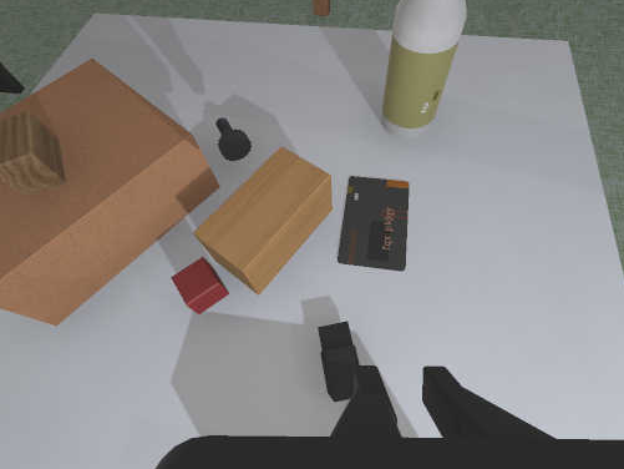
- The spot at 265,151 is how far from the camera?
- Roughly 33.8 cm from the viewpoint.
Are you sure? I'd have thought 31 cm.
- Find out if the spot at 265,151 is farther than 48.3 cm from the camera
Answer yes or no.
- No
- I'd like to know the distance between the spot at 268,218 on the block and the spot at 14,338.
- Approximately 21.6 cm.
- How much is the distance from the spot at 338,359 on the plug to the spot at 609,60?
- They're about 190.4 cm apart.
